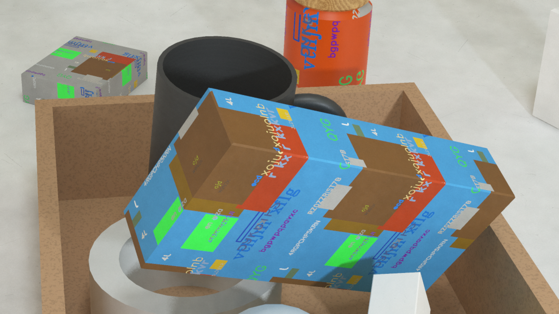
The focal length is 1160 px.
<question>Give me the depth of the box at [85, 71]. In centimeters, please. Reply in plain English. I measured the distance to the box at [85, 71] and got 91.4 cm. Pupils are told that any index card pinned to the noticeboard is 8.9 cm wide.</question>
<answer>91.4 cm from the camera.</answer>
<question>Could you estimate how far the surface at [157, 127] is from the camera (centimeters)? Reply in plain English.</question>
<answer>Depth: 65.5 cm.</answer>
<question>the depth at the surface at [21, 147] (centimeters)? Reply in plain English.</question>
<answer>The depth is 85.8 cm.</answer>
